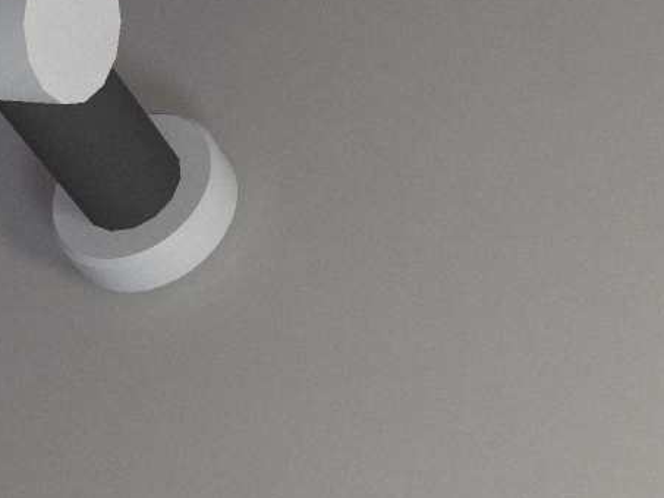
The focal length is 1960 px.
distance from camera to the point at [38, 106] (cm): 107.4
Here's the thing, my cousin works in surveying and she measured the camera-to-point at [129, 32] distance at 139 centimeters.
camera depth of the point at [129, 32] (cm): 139
